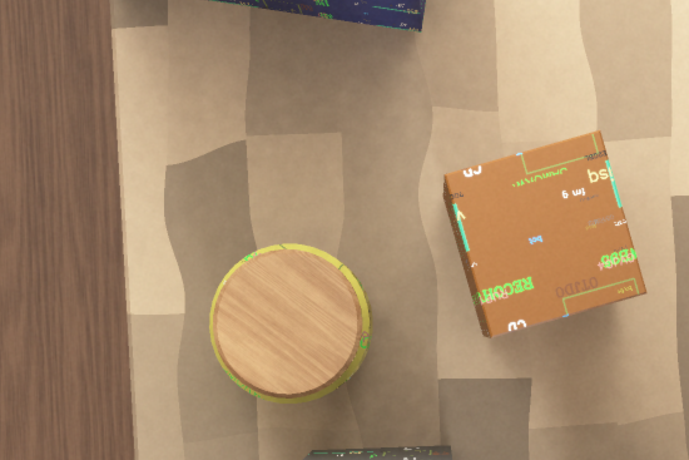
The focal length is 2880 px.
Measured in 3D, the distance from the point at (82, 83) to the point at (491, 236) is 892 millimeters.
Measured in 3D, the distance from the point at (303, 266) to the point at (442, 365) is 126 millimeters.
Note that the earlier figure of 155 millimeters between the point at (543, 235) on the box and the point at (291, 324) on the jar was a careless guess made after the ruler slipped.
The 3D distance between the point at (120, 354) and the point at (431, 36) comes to 691 millimeters.
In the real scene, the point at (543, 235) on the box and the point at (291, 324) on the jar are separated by 153 millimeters, point to point.
